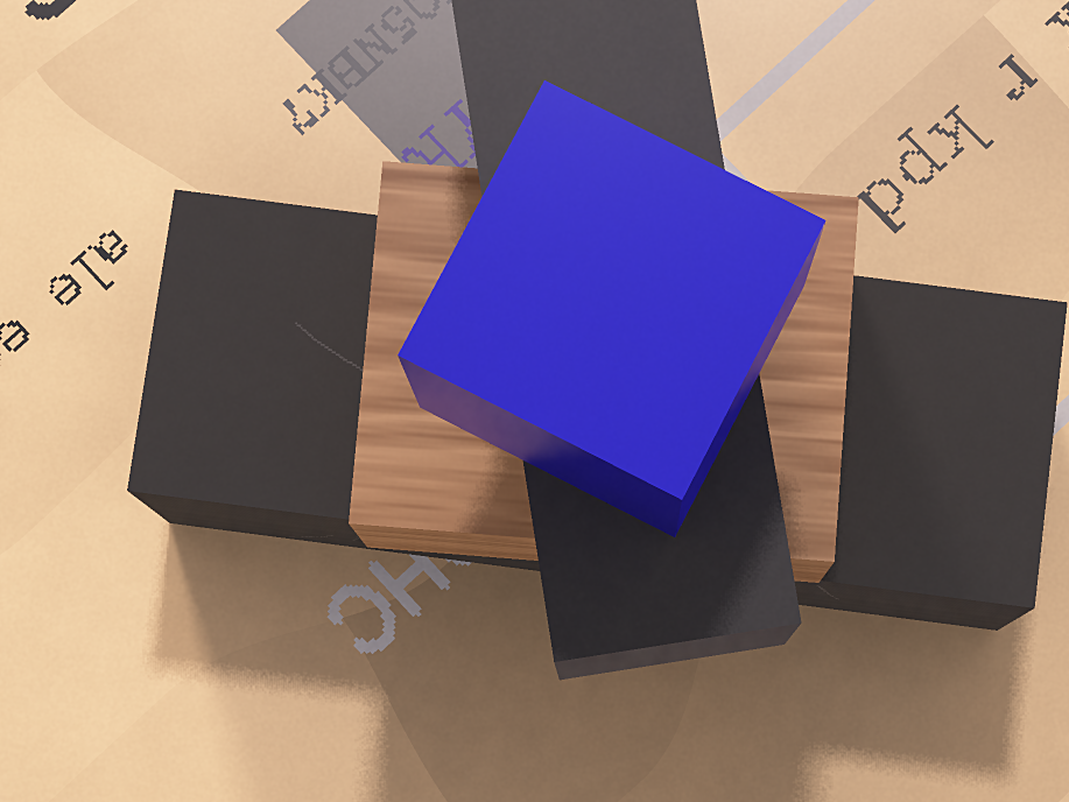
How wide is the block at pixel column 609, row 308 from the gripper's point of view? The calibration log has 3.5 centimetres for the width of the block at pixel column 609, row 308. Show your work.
True size = 3.5 cm (given)
There's nothing to calculate: the width is 3.5 cm.
